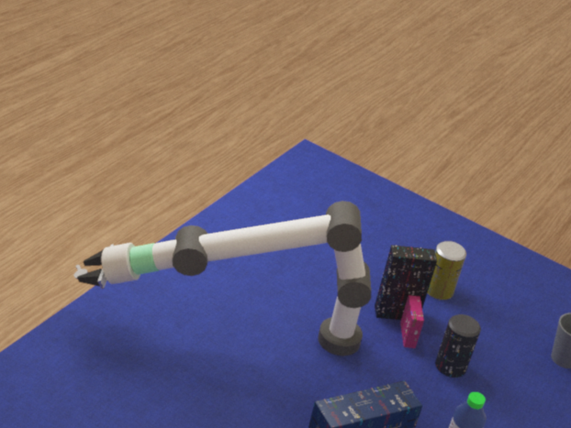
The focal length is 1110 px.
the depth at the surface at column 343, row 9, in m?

5.63 metres

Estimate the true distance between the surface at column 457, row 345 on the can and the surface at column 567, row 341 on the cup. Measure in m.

0.26 metres

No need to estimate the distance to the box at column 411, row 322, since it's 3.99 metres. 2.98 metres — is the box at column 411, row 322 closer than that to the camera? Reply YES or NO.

NO

